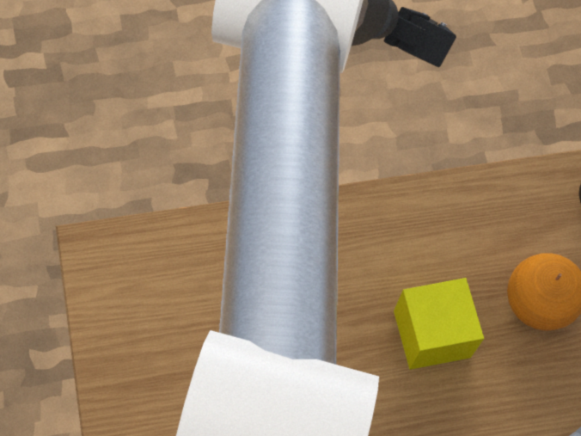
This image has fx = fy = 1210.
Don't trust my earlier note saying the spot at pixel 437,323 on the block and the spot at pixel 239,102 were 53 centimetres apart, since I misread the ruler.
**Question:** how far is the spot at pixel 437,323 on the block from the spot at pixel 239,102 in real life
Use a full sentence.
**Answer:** Measured point to point, the spot at pixel 437,323 on the block and the spot at pixel 239,102 are 44 centimetres apart.

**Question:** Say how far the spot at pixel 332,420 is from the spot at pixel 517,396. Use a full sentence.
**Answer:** The 3D distance between the spot at pixel 332,420 and the spot at pixel 517,396 comes to 58 centimetres.

